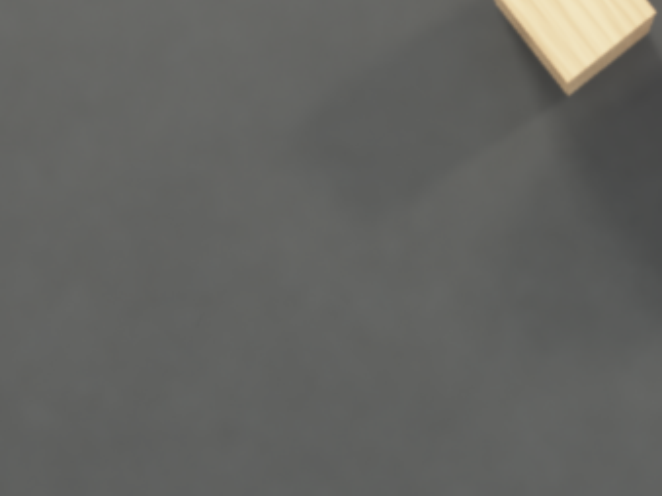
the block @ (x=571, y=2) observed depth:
14 in
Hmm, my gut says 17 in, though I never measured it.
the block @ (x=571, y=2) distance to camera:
14 in
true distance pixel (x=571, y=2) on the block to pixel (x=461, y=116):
2 in
